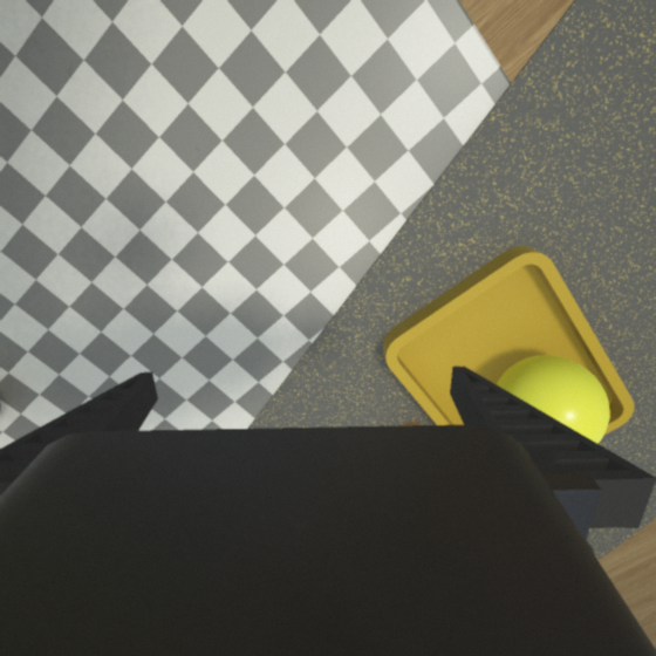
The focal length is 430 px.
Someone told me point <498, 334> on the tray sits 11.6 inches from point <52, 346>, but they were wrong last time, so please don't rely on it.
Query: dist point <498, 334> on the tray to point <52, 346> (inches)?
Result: 12.1 inches
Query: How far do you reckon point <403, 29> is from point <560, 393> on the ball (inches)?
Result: 8.5 inches
